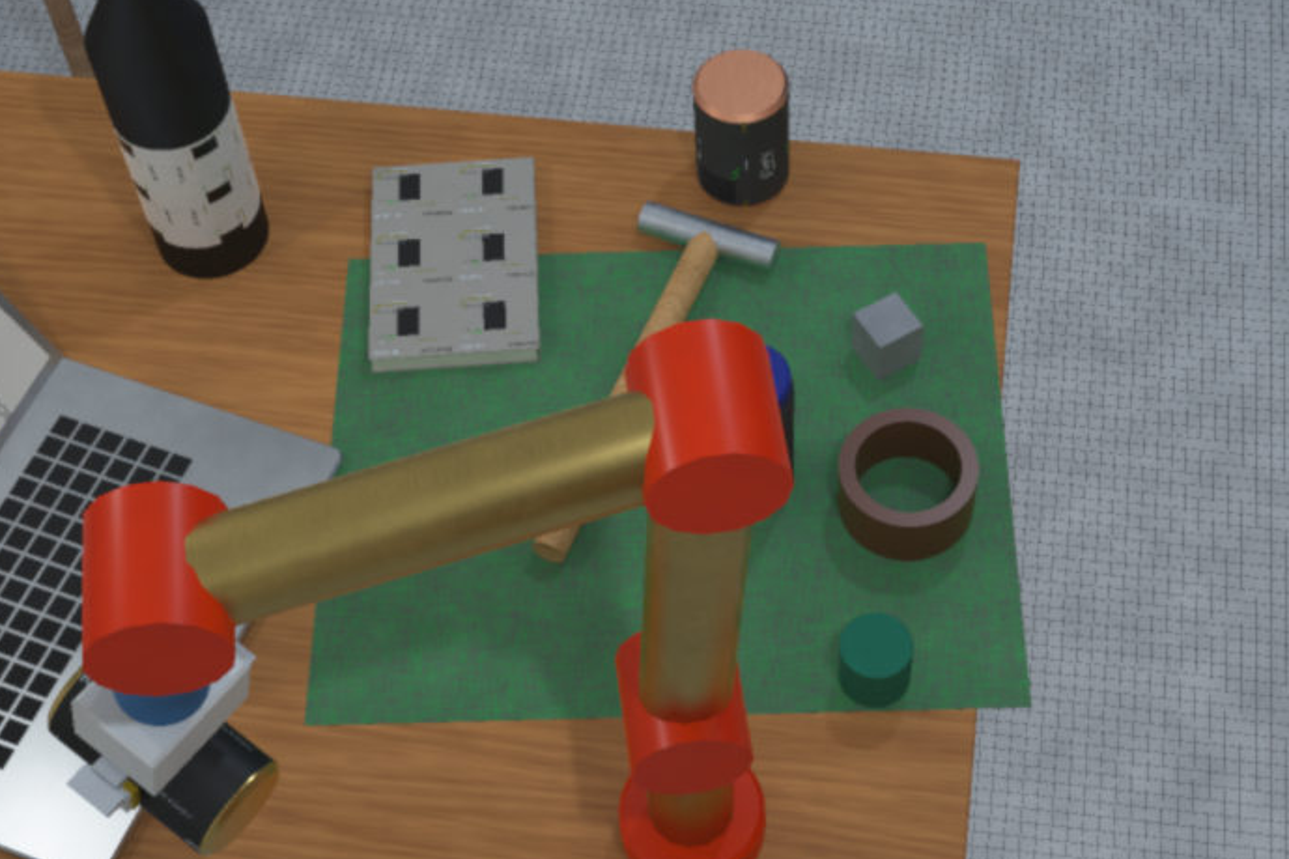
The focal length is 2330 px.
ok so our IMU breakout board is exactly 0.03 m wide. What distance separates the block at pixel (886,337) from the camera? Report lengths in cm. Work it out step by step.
Actual span ≈ 5.4 cm
Opposite edges: (855, 352), (919, 320)
Apparent span = √((919 - 855)² + (352 - 320)²) = 72 px
Distance = focal length · actual span / apparent span = 2330 · 5.4 / 72 = 174.8 cm
